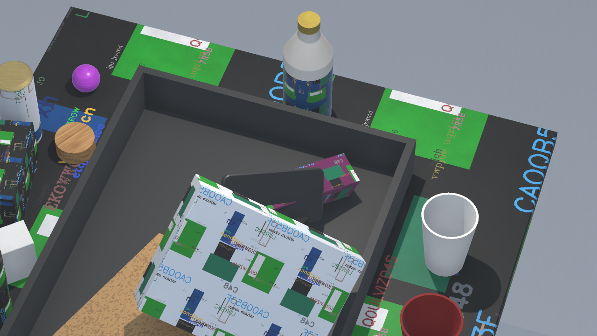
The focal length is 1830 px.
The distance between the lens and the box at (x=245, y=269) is 2.2 m.
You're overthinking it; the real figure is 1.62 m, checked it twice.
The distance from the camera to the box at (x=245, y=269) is 1.62 m.
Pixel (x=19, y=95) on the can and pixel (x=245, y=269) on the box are 0.33 m apart.
